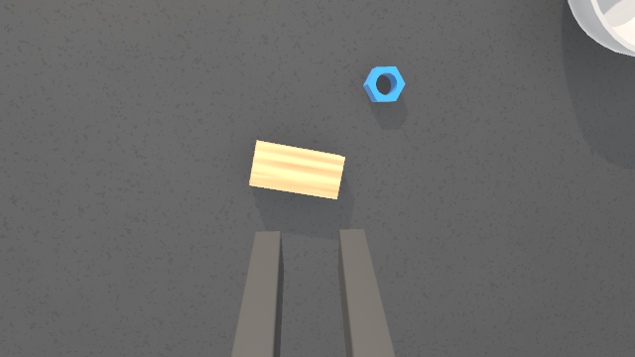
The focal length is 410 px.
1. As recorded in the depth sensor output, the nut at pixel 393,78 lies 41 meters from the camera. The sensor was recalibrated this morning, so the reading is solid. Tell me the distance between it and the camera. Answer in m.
Roughly 0.238 meters. The 41 meters figure must have the wrong number or unit.
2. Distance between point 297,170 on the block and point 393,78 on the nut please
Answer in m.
0.078 meters.
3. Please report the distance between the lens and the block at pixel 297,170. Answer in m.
0.225 meters.
